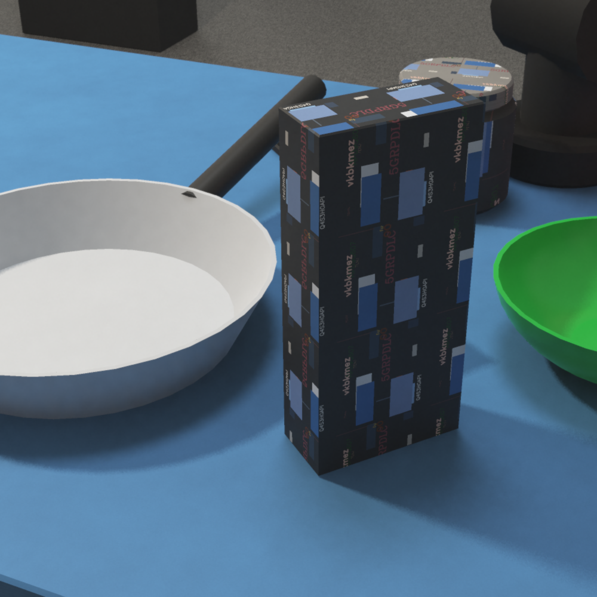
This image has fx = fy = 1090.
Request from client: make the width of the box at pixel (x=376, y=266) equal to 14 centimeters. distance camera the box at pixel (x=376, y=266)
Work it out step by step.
Real span ≈ 9.3 cm
Edge pixels: (282, 278), (470, 274)
Span in the image = √((470 - 282)² + (278 - 274)²) = 188 px
Distance = focal length × real span / span in the image = 1090 × 9.3 / 188 = 53.9 cm
